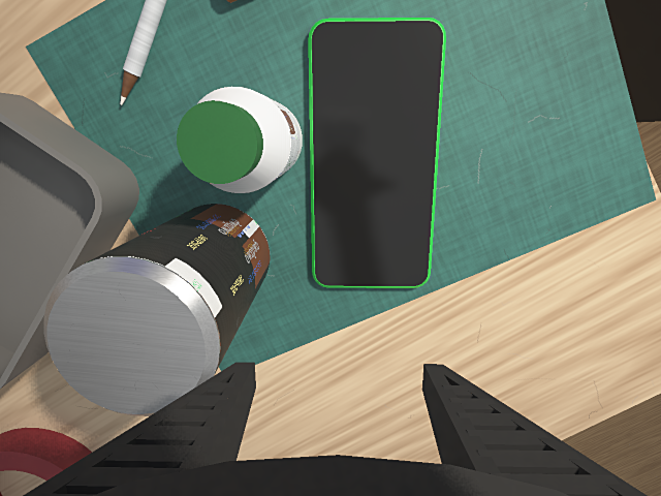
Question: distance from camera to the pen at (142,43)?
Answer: Looks like 22.5 cm.

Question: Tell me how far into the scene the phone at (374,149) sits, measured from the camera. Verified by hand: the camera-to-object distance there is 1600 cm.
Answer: Roughly 23.8 cm. The 1600 cm figure must have the wrong number or unit.

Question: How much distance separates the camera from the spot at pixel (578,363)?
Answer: Maybe 28.2 cm.

